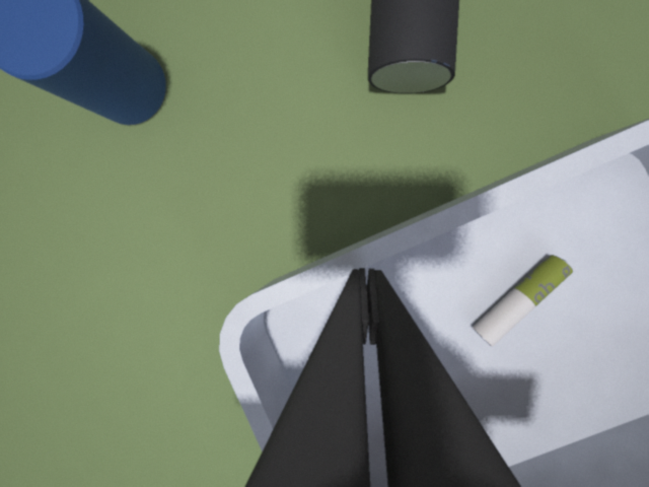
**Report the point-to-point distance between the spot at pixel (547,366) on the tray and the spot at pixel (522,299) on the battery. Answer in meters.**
Approximately 0.04m

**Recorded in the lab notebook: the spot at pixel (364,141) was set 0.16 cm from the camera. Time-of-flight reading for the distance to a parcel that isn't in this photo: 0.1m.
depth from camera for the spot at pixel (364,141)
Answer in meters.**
0.16 cm can't be right. It looks like about 0.16m.

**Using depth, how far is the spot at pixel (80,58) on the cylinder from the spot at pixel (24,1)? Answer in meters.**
Approximately 0.02m

